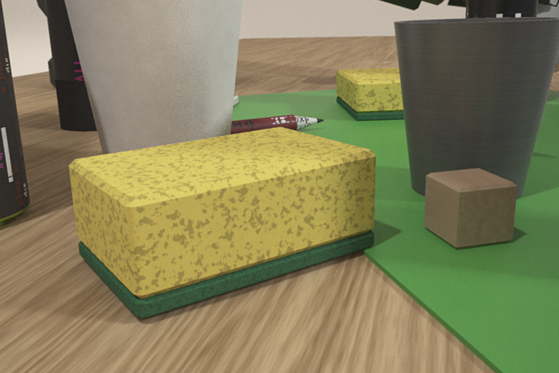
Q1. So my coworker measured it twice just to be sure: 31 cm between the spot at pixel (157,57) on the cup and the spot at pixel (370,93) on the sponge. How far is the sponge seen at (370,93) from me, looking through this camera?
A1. 62.3 cm.

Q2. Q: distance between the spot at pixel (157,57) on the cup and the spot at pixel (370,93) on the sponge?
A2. 31 cm.

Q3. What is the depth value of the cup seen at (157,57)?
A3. 36.6 cm.

